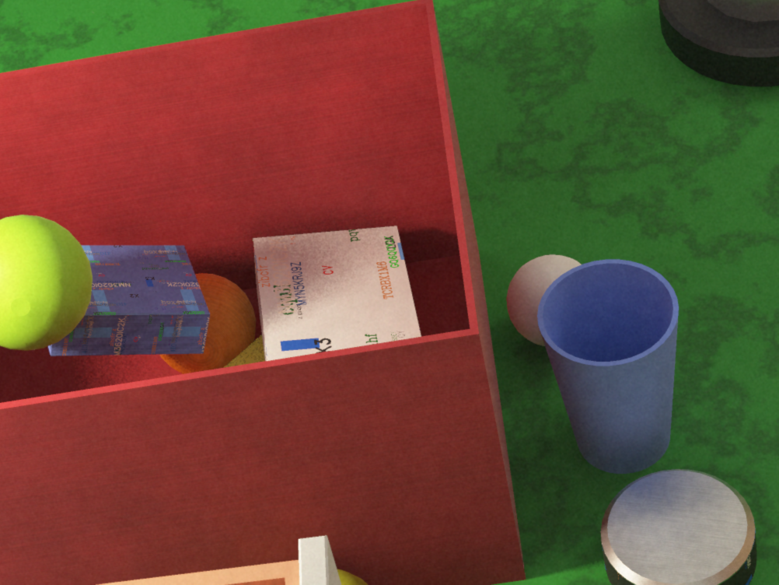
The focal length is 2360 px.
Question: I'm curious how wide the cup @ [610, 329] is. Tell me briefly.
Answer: 0.2 feet wide.

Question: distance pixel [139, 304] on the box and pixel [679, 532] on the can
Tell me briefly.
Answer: Roughly 1.1 feet.

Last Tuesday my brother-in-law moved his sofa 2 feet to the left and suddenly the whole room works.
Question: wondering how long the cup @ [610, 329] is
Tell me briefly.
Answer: It's about 0.4 feet long.

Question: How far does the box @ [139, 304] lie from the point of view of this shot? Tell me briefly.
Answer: About 4.6 feet.

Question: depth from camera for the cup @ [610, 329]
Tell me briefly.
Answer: Approximately 4.5 feet.

